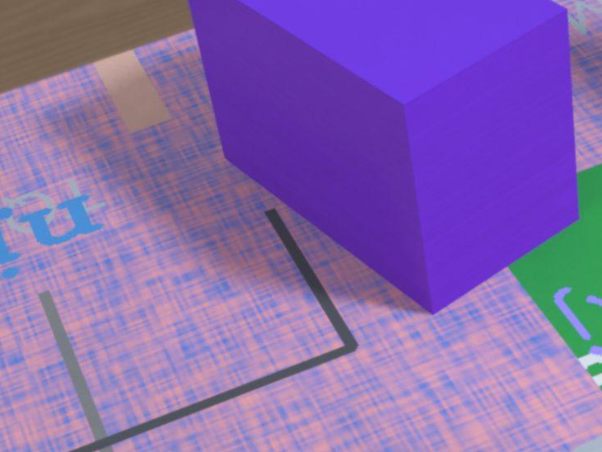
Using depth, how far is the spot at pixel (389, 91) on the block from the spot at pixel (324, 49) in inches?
1.1
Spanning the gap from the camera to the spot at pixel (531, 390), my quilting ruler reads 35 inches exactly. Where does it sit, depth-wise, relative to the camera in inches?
35
